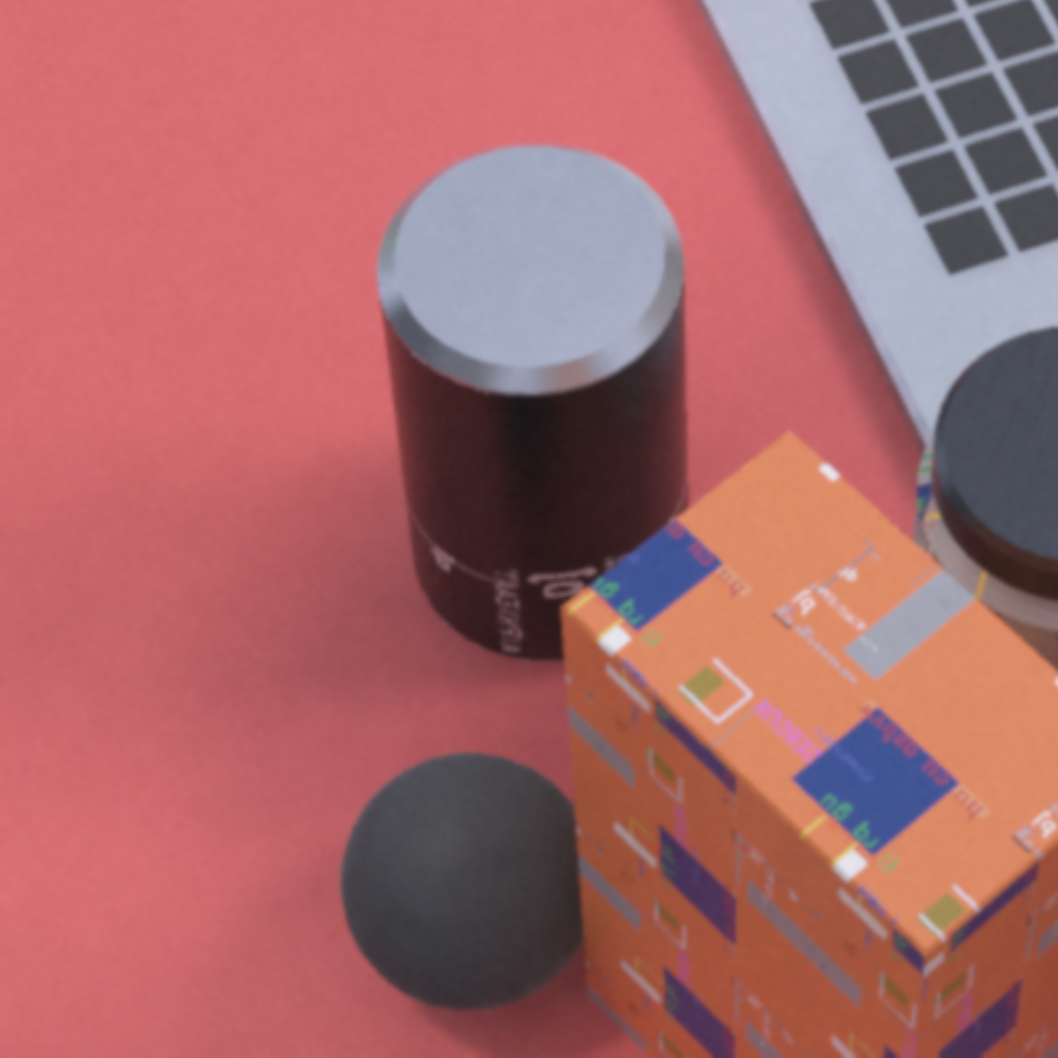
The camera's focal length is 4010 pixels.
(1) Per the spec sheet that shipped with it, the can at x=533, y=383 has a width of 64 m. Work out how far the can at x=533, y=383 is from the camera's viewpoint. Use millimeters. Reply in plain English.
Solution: Somewhere near 842 mm.
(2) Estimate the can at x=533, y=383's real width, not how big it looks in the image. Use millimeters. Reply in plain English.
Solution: That 64 m doesn't fit this picture. I'd estimate 64 mm.
